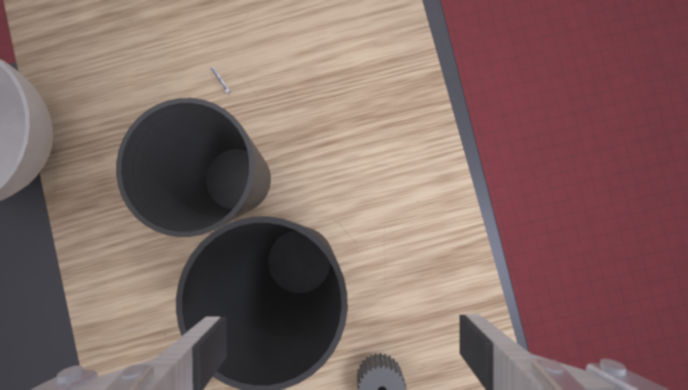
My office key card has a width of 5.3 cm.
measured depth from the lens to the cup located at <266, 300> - 20.5 cm.
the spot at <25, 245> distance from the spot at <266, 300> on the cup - 22.3 cm.
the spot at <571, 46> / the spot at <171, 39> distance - 127.1 cm.
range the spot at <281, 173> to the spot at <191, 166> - 6.9 cm.
